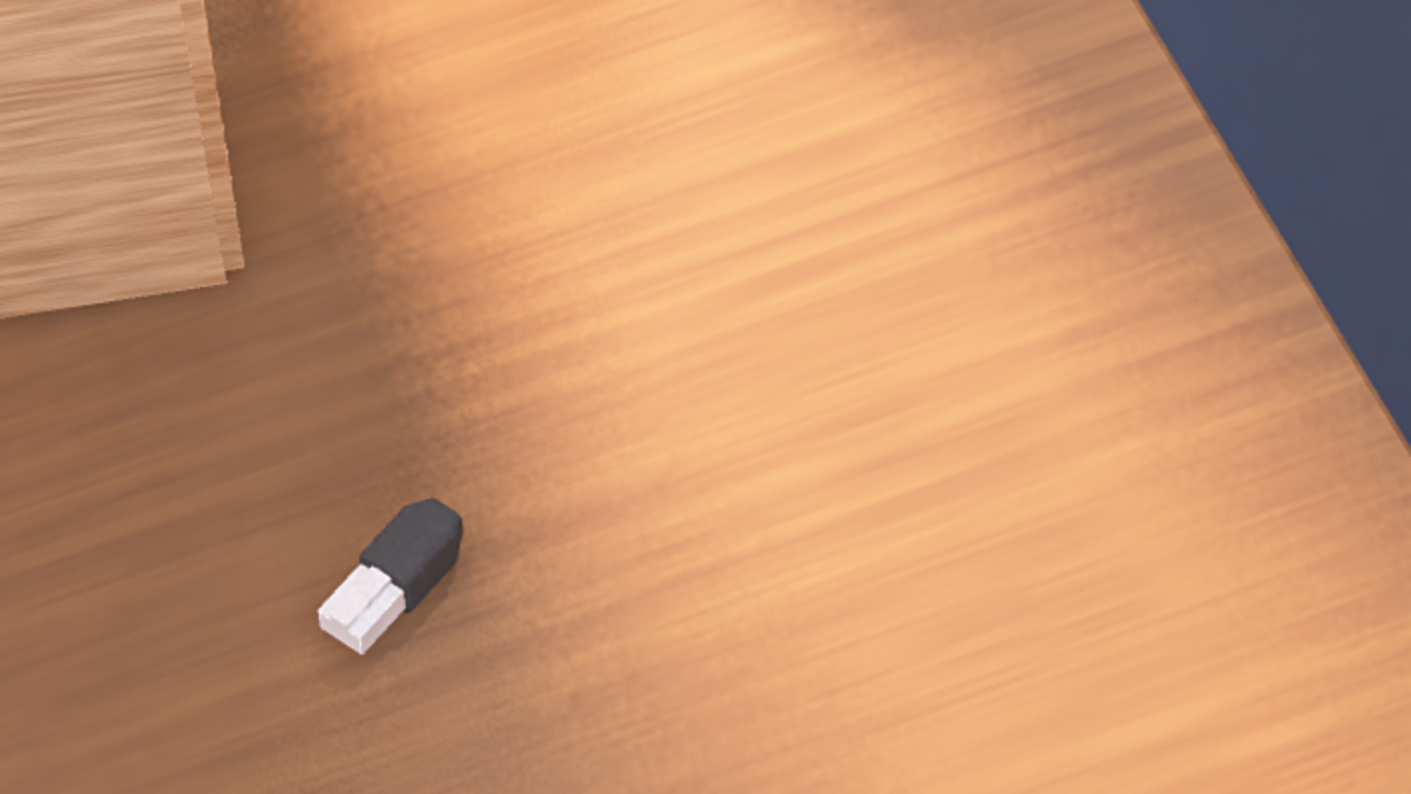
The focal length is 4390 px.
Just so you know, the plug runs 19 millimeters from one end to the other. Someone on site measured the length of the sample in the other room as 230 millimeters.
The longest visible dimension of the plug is 19 millimeters.
